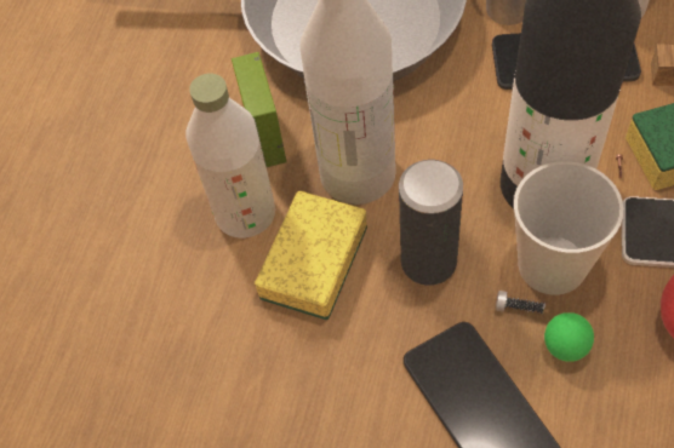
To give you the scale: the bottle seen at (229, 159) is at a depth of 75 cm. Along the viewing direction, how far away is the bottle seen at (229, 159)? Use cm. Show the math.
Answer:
Depth ≈ 75.0 cm (your figure)
There's nothing to calculate: the depth is 75.0 cm.
